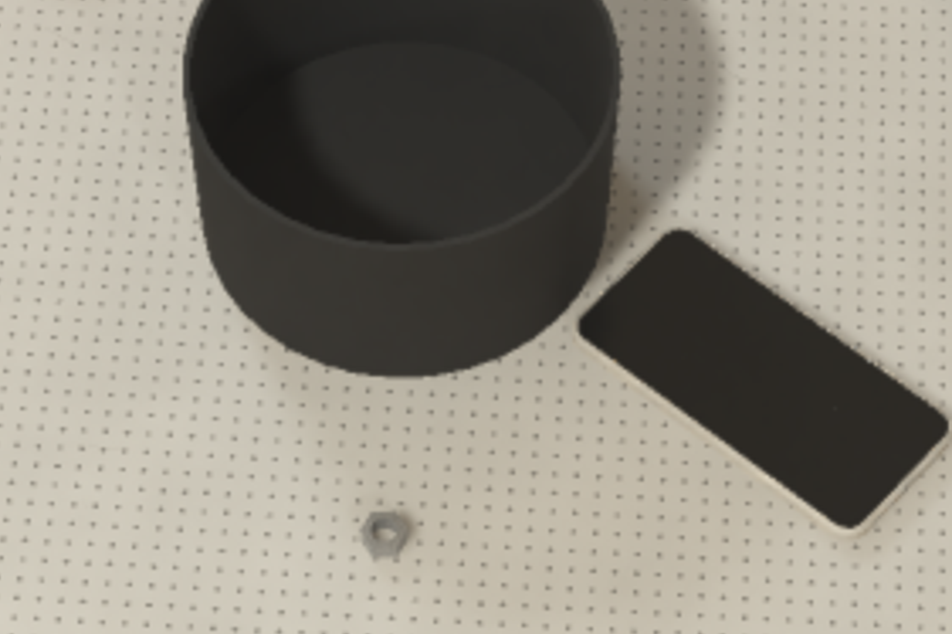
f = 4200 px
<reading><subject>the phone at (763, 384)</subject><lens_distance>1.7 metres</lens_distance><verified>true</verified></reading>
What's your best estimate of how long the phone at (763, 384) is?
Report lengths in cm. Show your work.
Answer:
Depth ≈ 170.0 cm (your figure)
Edges: (617, 277), (905, 486)
Span in pixels = sqrt((905 - 617)^2 + (486 - 277)^2) = 356 px
Actual span = depth * span in pixels / focal length = 170.0 * 356 / 4200 = 14.4 cm
